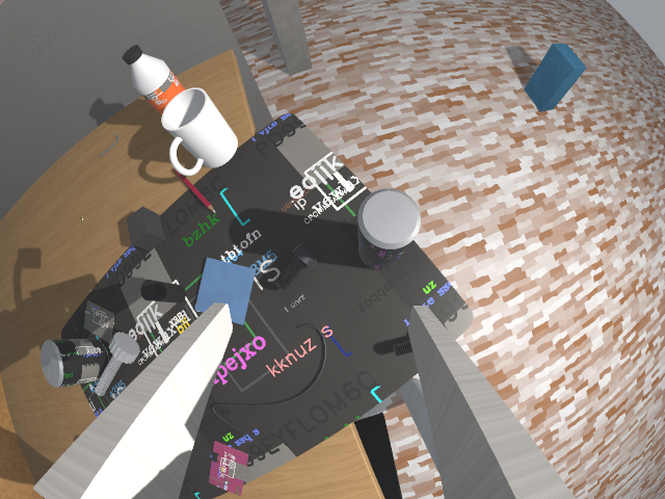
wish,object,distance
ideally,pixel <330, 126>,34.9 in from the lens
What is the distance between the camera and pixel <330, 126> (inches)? 48.1 in.
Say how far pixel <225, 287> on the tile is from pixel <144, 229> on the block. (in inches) 5.9 in.
